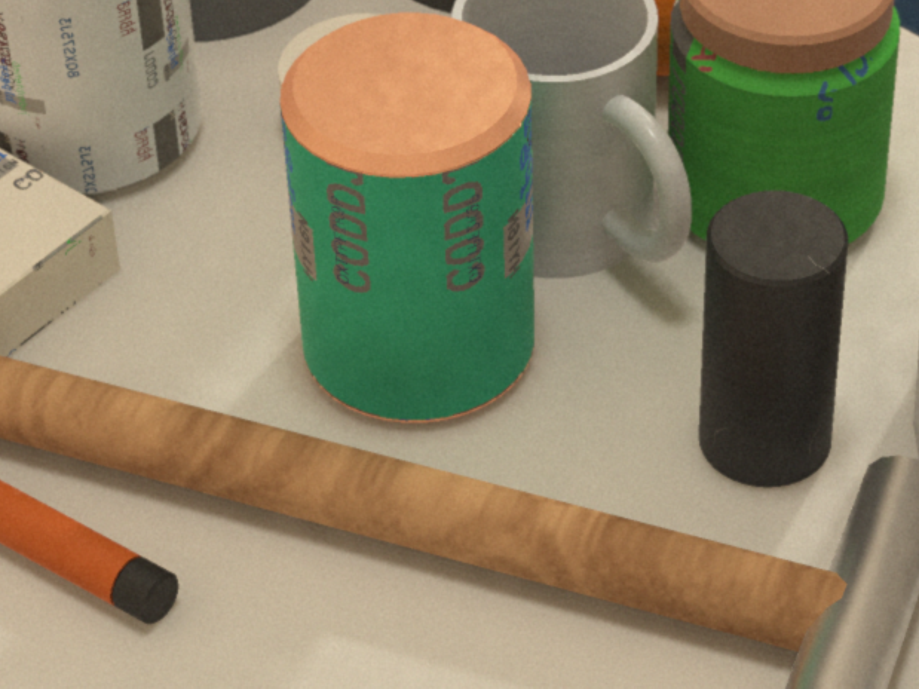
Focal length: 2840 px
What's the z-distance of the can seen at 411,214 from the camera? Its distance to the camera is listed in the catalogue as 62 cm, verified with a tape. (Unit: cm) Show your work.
Depth = 62.0 cm, as given
No estimate is needed, so the answer is 62.0 cm.
